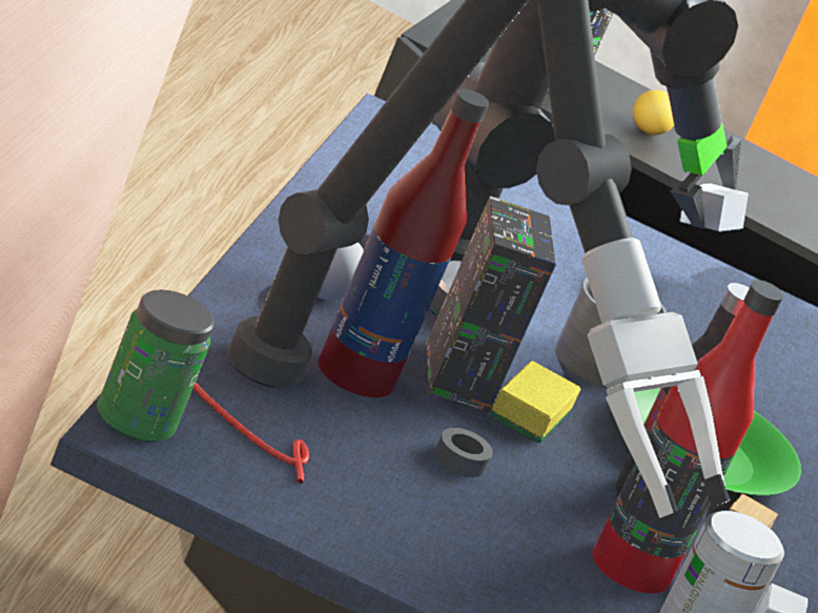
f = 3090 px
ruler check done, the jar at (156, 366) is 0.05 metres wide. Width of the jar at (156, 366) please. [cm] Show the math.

True span ≈ 5.0 cm, as given
There's nothing to calculate: the width is 5.0 cm.
